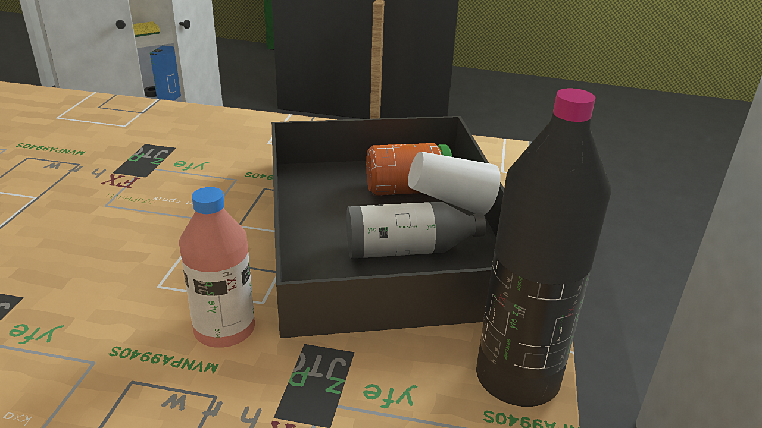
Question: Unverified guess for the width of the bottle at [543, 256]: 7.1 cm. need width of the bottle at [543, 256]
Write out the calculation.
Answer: Distance: about 57.3 cm
Opposite edges: (497, 234), (593, 259)
Size in pixels = sqrt((593 - 497)^2 + (259 - 234)^2) = 99 px
Focal length: about 660 px
Actual size = distance * size in pixels / focal length = 57.3 * 99 / 660 = 8.6 cm
